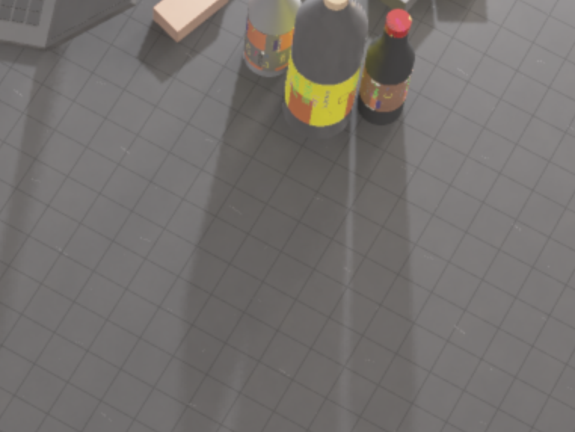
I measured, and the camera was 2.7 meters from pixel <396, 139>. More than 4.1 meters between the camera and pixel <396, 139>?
No

